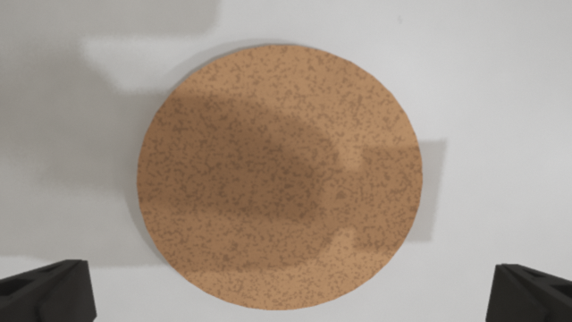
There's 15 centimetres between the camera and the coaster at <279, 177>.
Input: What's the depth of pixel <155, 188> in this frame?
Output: 14.9 centimetres
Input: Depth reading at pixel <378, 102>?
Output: 14.2 centimetres
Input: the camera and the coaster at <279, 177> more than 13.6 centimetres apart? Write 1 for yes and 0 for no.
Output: 1
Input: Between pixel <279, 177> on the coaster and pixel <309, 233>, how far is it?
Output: 2.9 centimetres
